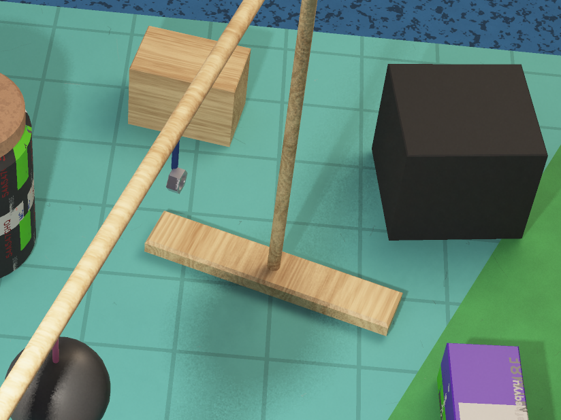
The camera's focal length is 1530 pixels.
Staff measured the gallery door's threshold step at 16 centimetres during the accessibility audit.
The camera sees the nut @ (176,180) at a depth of 62.8 centimetres.
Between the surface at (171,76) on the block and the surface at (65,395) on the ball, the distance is 46.1 centimetres.
